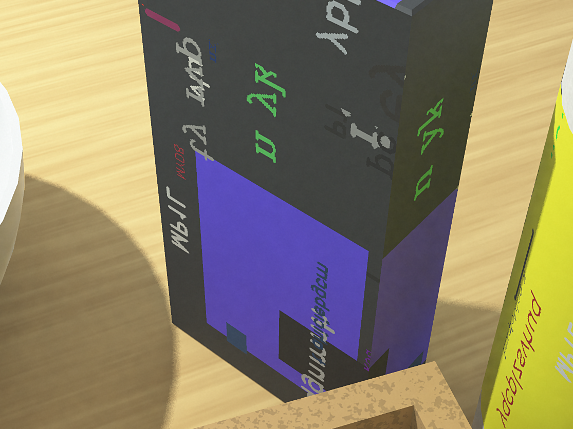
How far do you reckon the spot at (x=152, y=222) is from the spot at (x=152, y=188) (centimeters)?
2 cm
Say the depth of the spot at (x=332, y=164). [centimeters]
25.7 cm
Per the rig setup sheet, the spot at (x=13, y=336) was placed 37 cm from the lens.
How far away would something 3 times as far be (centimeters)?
111 cm
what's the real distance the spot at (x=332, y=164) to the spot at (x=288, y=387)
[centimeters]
11 cm
